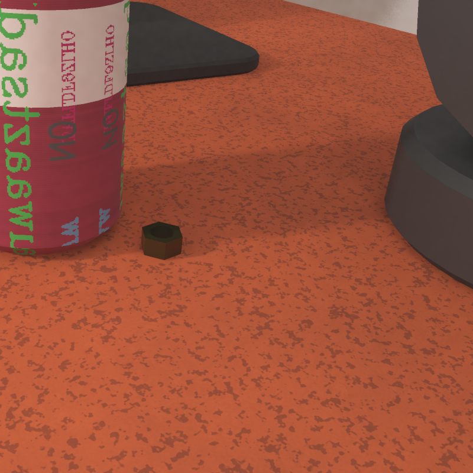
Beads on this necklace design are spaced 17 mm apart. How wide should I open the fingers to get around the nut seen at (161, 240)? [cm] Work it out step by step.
Depth ≈ 22.8 cm
Endpoints: (141, 239), (181, 242)
Apparent span = √((181 - 141)² + (242 - 239)²) = 40 px
Focal length ≈ 690 px
Actual span = depth × apparent span / focal length = 22.8 × 40 / 690 = 1.3 cm
